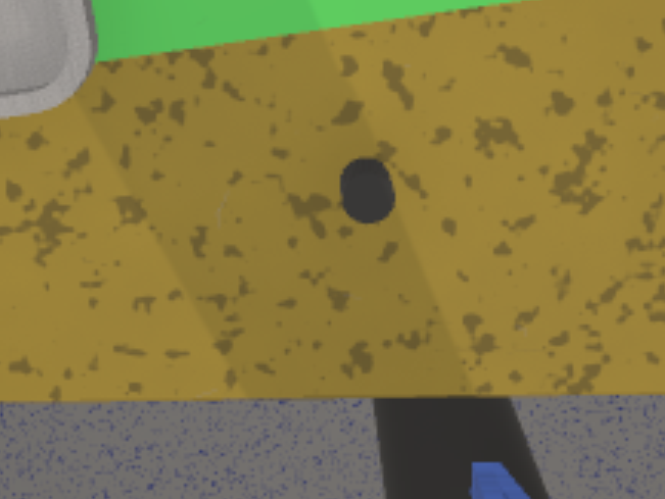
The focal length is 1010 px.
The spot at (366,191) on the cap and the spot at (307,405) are 106 cm apart.
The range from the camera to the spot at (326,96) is 37 cm.
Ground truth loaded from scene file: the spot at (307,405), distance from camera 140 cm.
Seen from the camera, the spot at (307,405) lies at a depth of 140 cm.
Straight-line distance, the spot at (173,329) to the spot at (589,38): 19 cm.
